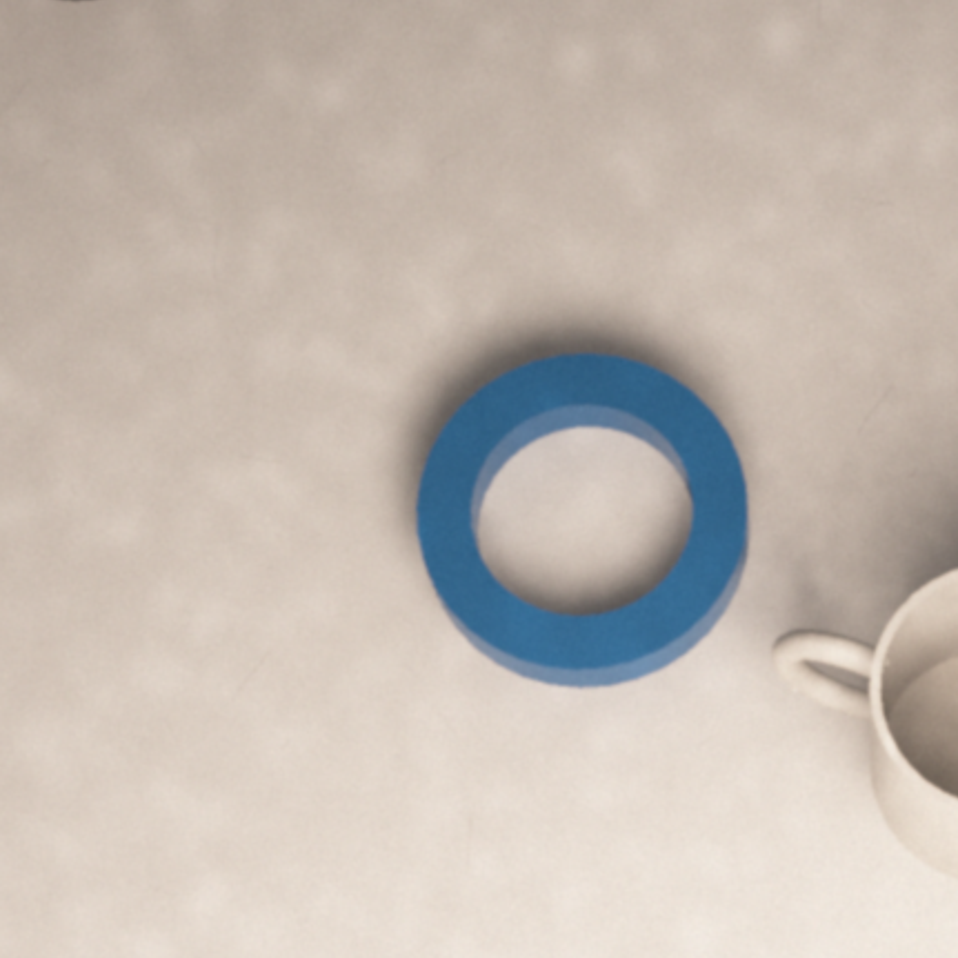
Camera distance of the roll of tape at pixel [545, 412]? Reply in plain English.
Estimated at 1.36 meters.
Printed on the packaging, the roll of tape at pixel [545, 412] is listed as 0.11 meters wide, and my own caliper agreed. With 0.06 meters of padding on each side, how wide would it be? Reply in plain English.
That comes to 0.23 meters.
